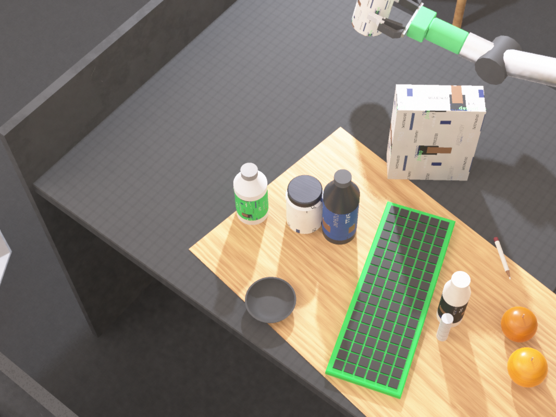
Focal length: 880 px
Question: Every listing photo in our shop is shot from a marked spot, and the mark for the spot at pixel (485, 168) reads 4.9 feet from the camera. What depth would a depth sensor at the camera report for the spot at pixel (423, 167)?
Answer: roughly 4.8 feet

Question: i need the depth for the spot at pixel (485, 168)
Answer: 4.9 feet

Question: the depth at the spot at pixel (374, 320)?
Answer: roughly 4.4 feet

